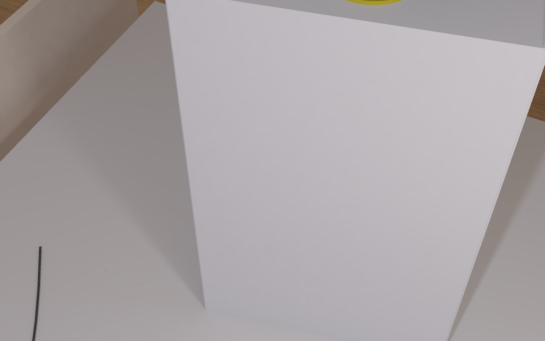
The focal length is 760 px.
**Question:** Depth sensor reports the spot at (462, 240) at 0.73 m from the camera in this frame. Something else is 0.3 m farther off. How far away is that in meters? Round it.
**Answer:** 1.03 m

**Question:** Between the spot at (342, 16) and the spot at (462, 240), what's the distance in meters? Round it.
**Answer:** approx. 0.27 m

